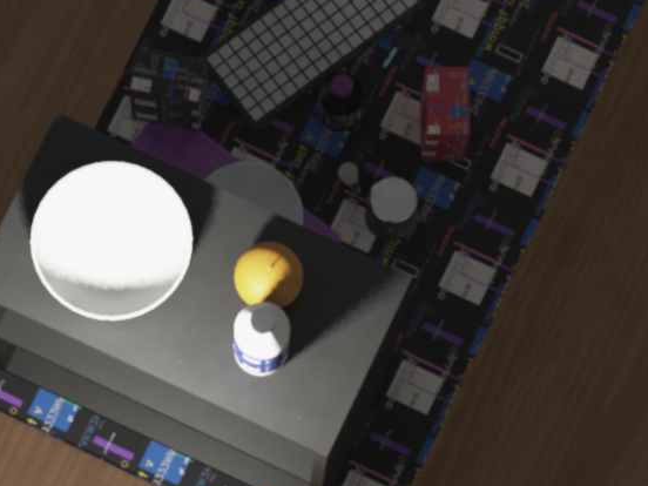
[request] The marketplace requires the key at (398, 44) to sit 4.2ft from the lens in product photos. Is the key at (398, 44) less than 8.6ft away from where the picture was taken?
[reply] No
